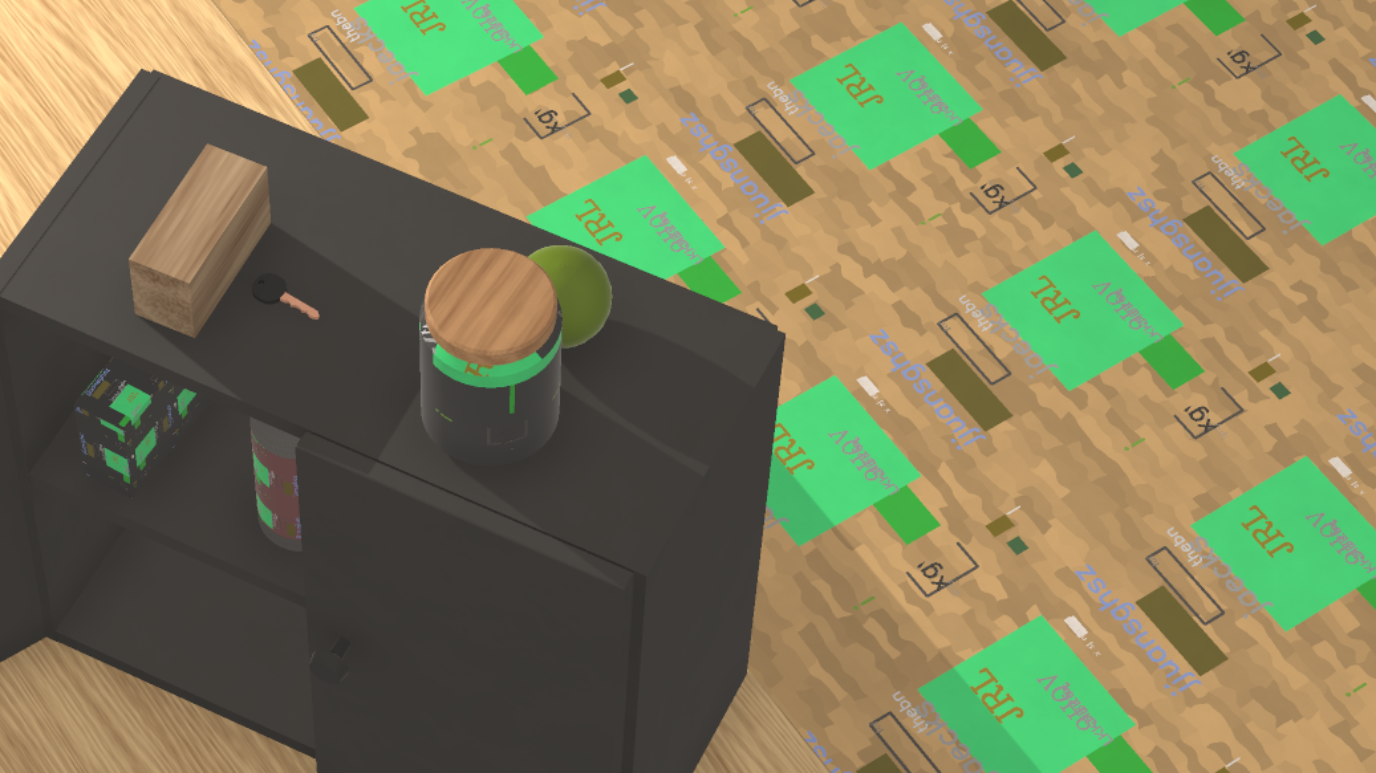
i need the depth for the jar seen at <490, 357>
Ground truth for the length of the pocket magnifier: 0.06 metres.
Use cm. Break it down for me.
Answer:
Physical size ~ 14.3 cm
Opposite edges: (490, 248), (490, 466)
Size in the image = 466 - 248 = 218 px
Focal length ~ 3780 px
Distance from the camera = focal length * physical size / size in the image = 3780 * 14.3 / 218 = 248.0 cm
